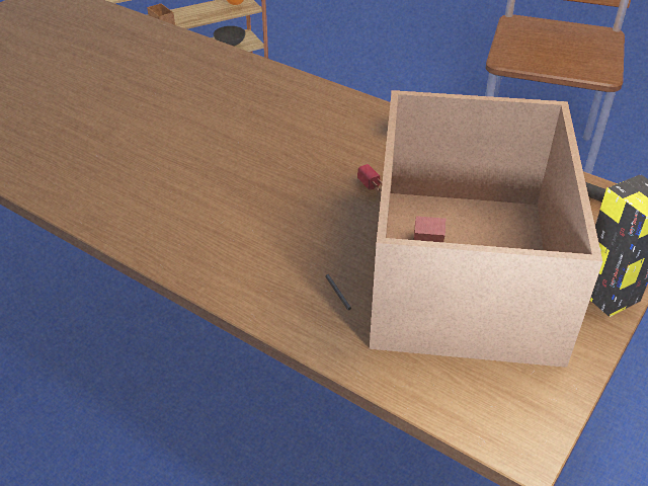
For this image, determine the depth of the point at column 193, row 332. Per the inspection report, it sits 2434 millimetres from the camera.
The depth is 2434 millimetres.

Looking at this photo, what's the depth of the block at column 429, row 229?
That's 1426 millimetres.

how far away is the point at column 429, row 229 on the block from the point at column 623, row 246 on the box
Straight line: 341 millimetres.

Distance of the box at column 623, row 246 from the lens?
Depth: 1239 millimetres.

